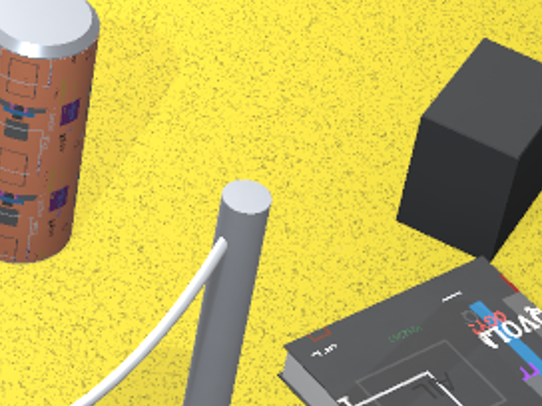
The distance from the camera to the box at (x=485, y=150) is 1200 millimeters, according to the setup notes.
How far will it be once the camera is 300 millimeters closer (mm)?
900 millimeters
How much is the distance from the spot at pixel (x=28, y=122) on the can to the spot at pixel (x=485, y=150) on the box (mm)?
210 millimeters
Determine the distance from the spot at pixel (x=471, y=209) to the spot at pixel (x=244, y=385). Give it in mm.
144 millimeters
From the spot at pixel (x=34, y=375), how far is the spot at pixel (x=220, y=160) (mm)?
170 millimeters
